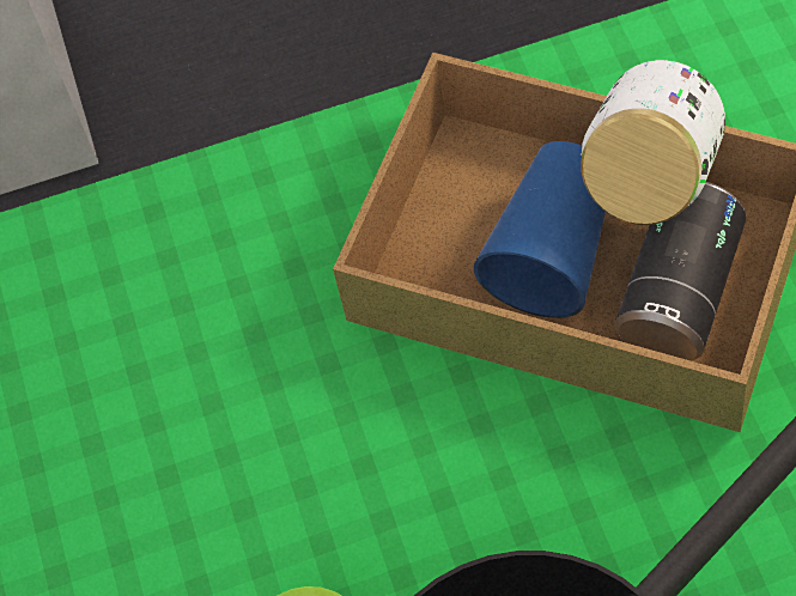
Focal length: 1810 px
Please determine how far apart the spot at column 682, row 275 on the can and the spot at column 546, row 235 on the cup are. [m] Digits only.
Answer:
0.1
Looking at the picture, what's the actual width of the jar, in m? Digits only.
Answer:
0.09
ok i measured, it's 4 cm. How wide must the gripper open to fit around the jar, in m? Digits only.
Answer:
0.04
